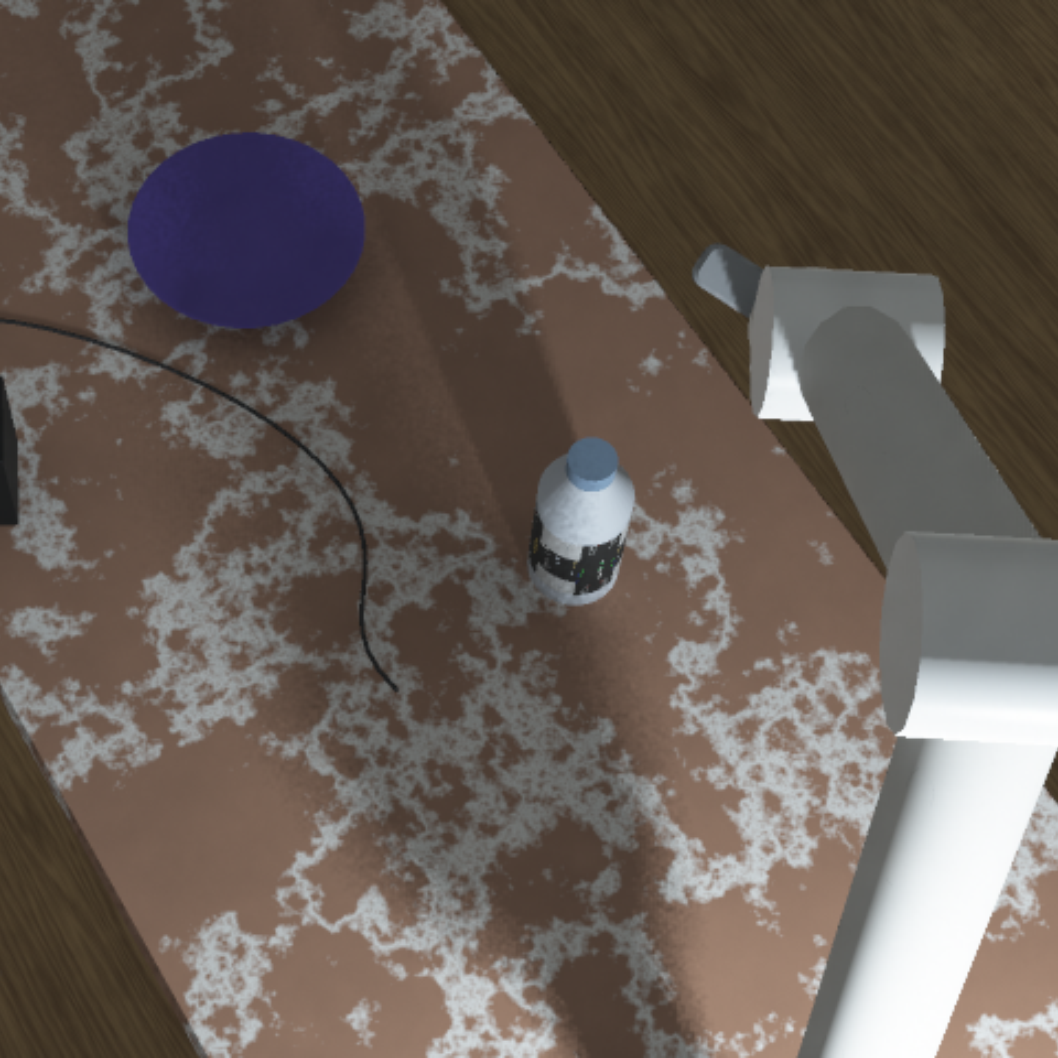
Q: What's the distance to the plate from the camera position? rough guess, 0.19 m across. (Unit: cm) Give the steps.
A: Real size ≈ 16.2 cm
Endpoints: (128, 230), (364, 230)
Size in pixels = 364 - 128 = 236 px
Focal length ≈ 2390 px
Depth = focal length * real size / size in pixels = 2390 * 16.2 / 236 = 164.1 cm
